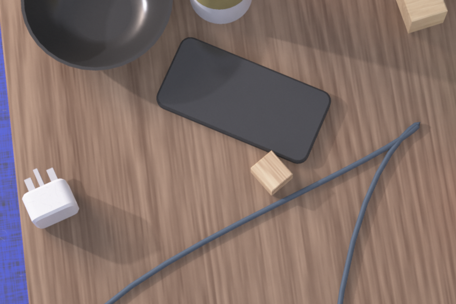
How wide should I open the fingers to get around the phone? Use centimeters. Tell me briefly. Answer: The span of the phone from edge to edge is 7.4 centimeters.
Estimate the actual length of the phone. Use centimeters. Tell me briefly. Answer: The overall length of the phone works out to 15.2 centimeters.
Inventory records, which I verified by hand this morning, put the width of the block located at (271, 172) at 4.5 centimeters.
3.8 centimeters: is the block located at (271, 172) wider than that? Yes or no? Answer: yes
